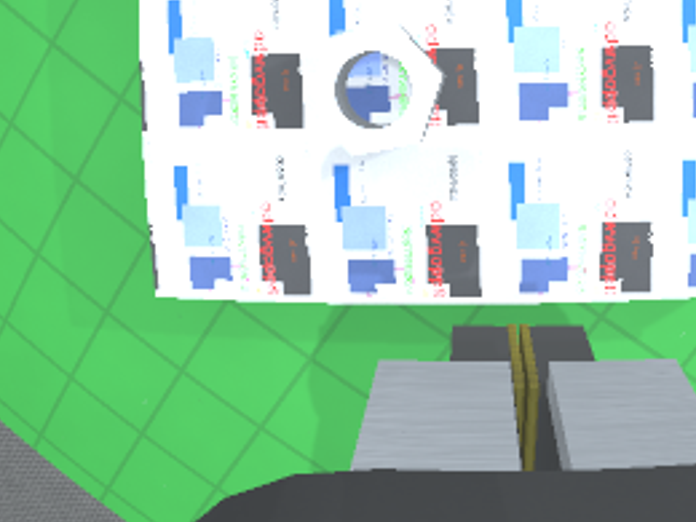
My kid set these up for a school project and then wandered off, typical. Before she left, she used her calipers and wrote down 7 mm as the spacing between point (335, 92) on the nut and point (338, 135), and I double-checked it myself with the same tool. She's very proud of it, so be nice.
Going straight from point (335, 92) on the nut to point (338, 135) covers 7 mm.
